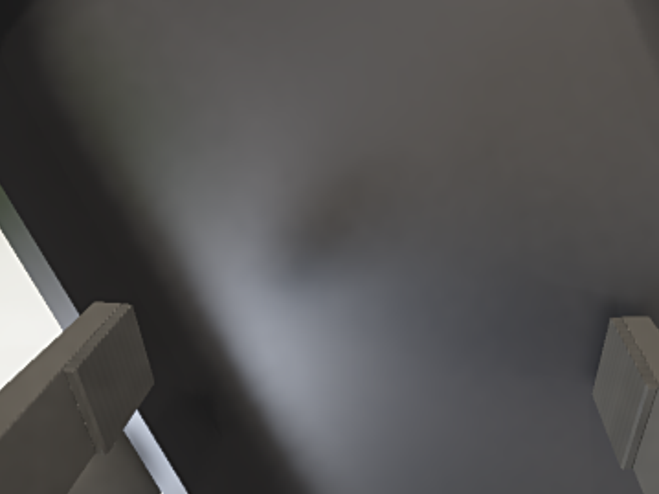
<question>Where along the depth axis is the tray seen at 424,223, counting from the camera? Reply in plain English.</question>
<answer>It's about 12 centimeters away.</answer>
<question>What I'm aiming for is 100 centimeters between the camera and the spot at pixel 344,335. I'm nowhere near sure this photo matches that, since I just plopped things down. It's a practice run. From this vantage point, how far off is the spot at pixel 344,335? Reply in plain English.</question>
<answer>It's 14 centimeters away.</answer>
